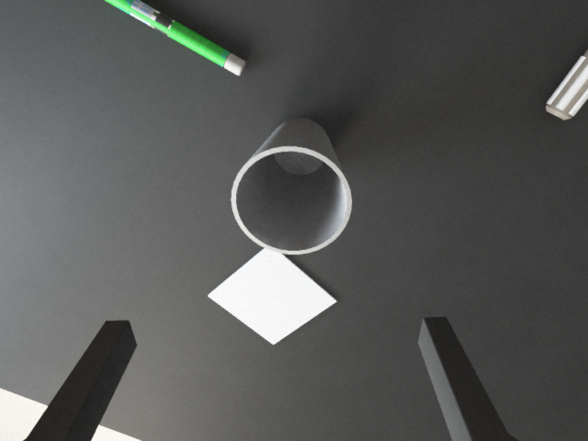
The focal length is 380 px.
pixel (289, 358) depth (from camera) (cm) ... 47
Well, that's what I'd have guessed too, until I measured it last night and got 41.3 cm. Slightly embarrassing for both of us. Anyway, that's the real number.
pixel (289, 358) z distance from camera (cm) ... 41.3
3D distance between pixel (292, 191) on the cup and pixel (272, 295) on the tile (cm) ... 13
